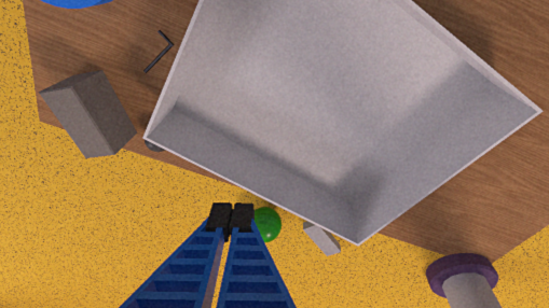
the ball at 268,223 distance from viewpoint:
329 mm
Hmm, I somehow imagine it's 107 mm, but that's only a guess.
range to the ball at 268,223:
329 mm
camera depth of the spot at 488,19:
210 mm
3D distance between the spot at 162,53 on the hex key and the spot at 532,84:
339 mm
